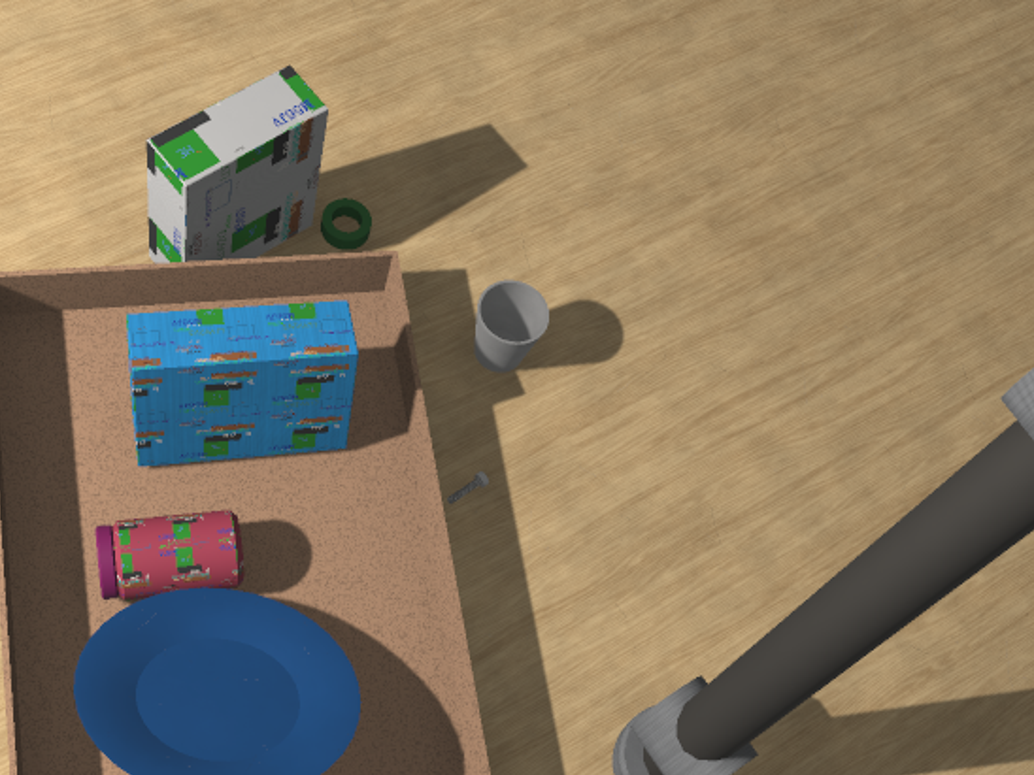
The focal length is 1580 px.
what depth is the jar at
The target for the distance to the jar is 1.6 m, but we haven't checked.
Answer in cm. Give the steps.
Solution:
True size ≈ 12.5 cm
Endpoints: (98, 563), (240, 548)
Size in pixels = √((240 - 98)² + (563 - 548)²) = 143 px
Depth = focal length × true size / size in pixels = 1580 × 12.5 / 143 = 138.1 cm
